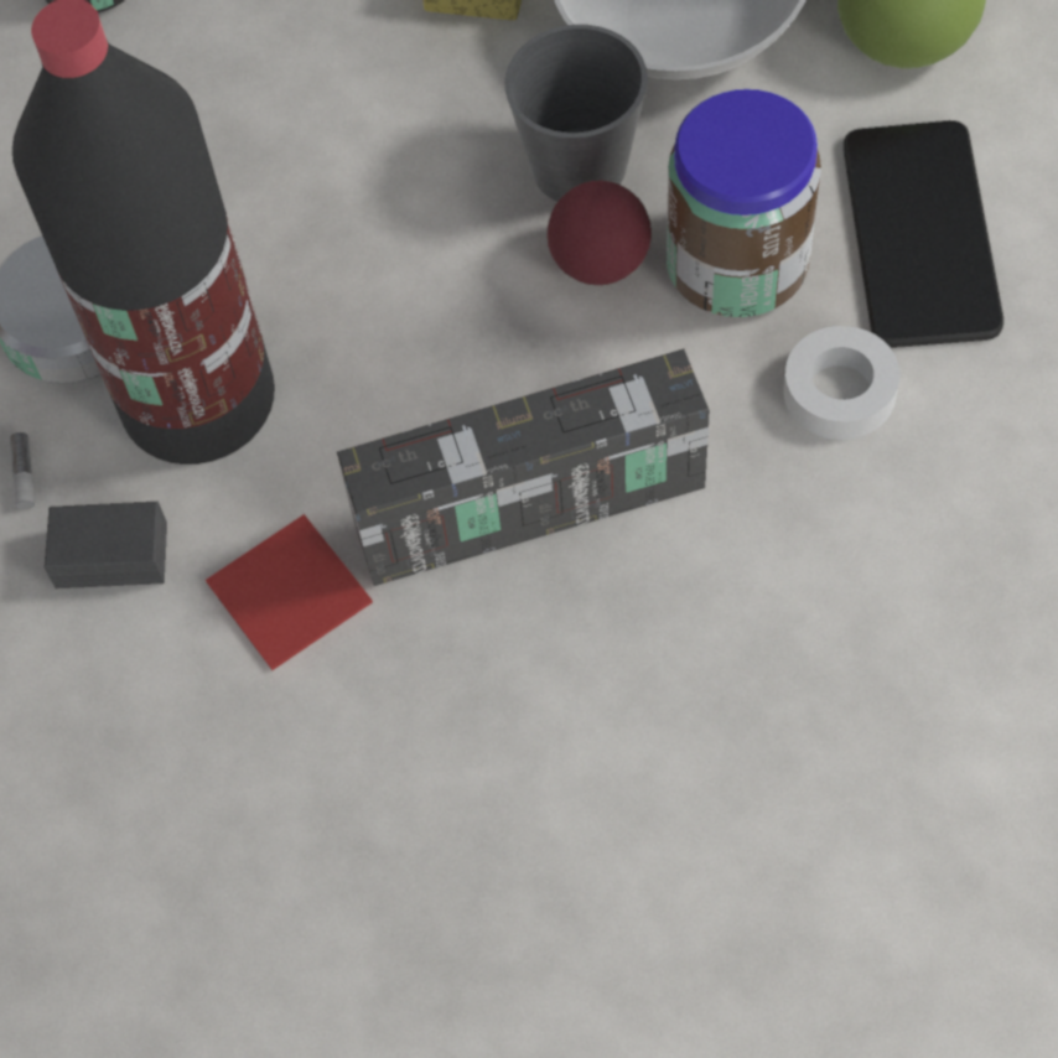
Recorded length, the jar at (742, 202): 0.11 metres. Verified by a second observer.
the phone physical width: 0.063 metres
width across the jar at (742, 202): 0.066 metres
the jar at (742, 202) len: 0.11 metres
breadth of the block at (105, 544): 0.038 metres
